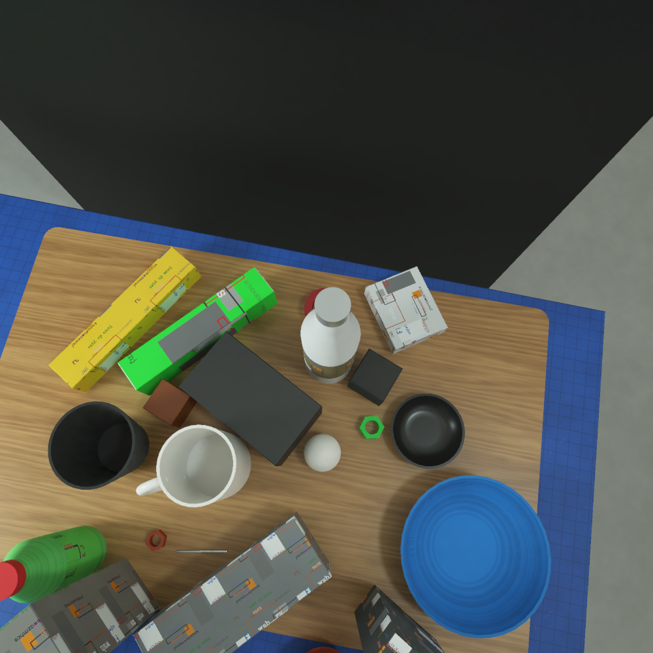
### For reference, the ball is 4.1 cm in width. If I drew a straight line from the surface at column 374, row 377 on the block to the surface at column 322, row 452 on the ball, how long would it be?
It comes to 10.5 cm.

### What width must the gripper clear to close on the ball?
4.1 cm

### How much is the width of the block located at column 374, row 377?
4.6 cm

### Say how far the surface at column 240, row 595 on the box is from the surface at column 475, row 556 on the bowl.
Straight line: 26.7 cm.

